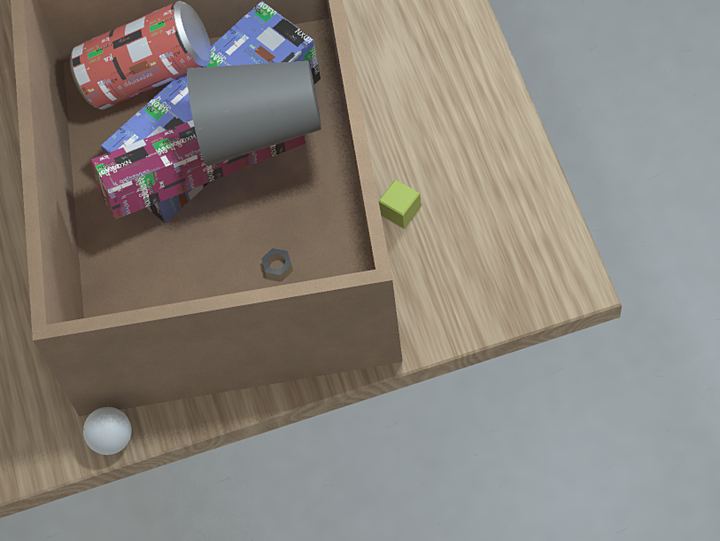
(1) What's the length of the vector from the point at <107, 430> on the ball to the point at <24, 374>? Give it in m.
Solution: That's roughly 0.12 m.
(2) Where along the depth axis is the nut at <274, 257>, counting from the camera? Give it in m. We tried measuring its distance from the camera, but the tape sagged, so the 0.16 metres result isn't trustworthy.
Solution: Roughly 1.55 m.
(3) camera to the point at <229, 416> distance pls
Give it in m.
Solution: Maybe 1.49 m.
